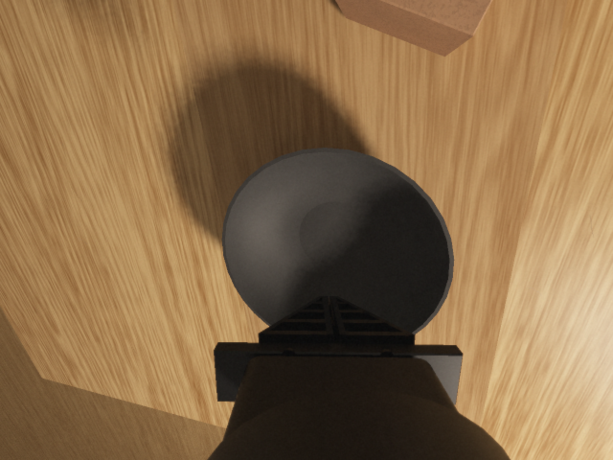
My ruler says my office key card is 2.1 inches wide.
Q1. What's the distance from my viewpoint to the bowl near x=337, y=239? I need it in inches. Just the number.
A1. 11.2

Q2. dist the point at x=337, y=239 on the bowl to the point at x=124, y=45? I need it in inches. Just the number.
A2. 10.5

